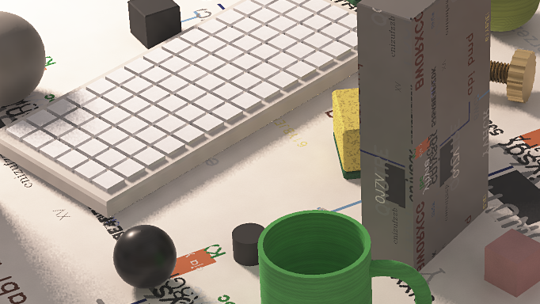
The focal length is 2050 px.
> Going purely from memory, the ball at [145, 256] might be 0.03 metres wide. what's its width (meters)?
0.04
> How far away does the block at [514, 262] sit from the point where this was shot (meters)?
1.29
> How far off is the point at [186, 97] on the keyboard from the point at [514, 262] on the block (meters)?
0.31
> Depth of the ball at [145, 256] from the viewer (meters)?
1.3
